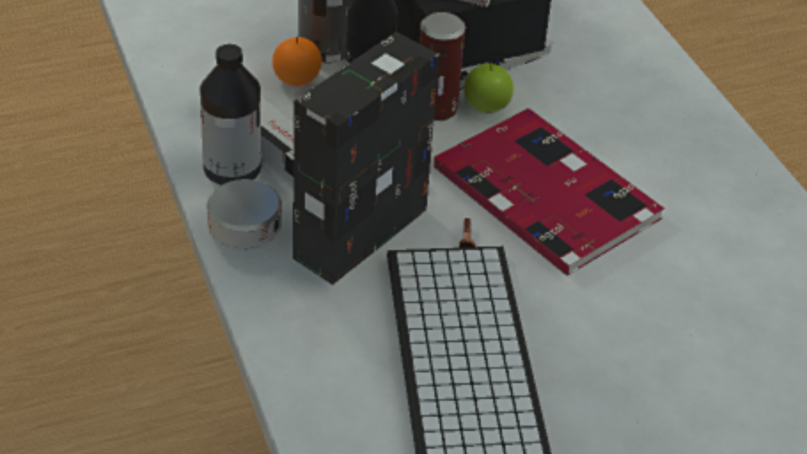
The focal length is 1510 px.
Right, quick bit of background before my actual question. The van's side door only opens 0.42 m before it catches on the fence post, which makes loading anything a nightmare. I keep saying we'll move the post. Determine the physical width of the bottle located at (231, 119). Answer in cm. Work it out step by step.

Distance ≈ 171.3 cm
Edges: (201, 114), (259, 114)
Size in the image = 259 - 201 = 58 px
Real size = distance × size in the image / focal length = 171.3 × 58 / 1510 = 6.6 cm
